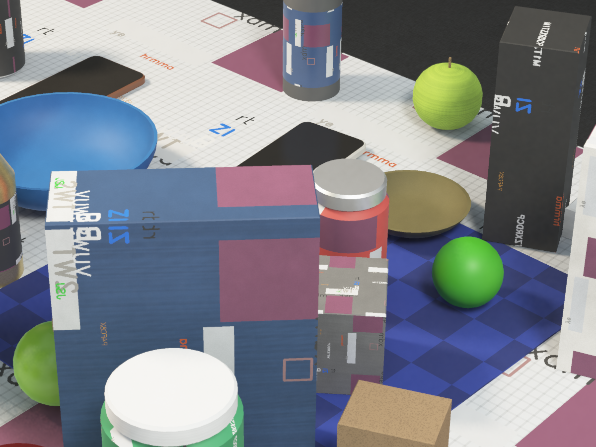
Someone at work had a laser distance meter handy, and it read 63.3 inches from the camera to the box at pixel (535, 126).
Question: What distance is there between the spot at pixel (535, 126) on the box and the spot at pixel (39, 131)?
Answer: approximately 22.8 inches

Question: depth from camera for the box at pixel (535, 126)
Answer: 63.3 inches

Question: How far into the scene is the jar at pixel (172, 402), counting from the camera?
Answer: approximately 46.1 inches

